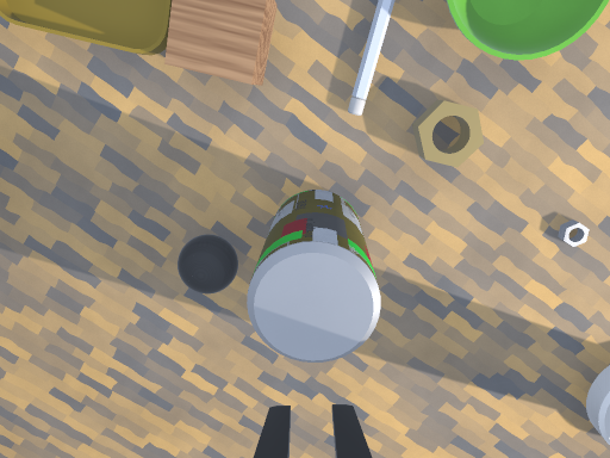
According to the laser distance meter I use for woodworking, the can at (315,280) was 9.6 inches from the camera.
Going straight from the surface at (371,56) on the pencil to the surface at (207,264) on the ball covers 8 inches.
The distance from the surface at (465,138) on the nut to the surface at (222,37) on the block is 7.7 inches.
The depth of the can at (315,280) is 9.6 inches.
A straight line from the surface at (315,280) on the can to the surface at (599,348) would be 12.9 inches long.
